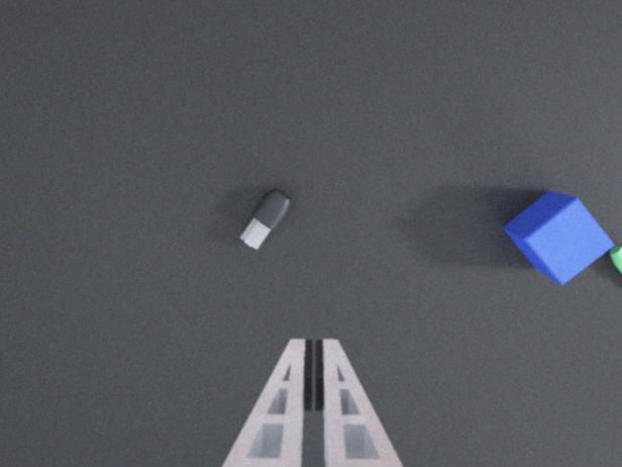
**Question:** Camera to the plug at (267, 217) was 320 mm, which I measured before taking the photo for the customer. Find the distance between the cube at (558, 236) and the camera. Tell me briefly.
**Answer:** That's 293 mm.

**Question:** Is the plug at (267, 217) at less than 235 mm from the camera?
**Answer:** Nope.

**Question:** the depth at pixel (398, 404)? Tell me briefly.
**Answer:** It's 361 mm away.

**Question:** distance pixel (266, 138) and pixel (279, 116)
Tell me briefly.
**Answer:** Straight line: 17 mm.

